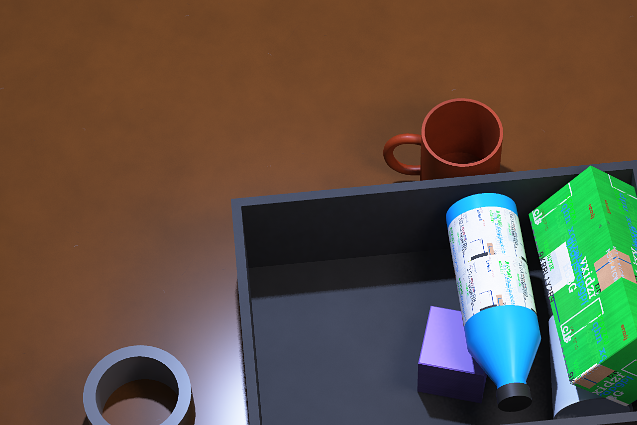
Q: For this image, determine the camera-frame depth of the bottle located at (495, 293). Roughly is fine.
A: 1.7 m
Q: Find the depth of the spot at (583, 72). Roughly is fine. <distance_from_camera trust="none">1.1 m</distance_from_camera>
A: 2 m
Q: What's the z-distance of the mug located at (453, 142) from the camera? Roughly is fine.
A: 1.9 m
